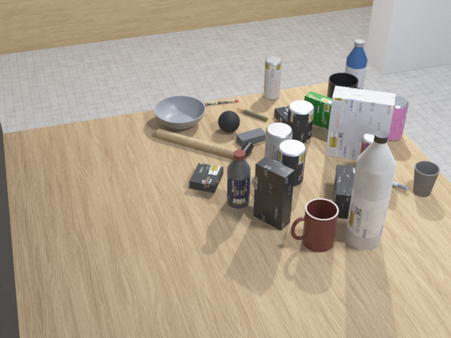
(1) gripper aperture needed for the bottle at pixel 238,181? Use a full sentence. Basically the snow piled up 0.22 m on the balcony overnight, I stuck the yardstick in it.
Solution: Measured across, the bottle at pixel 238,181 comes to 0.06 m.
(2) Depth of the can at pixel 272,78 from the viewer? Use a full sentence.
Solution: Measured from the camera, the can at pixel 272,78 is 2.12 m away.
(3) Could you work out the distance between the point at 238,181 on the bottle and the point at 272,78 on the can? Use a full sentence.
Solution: Between the point at 238,181 on the bottle and the point at 272,78 on the can, the distance is 0.55 m.
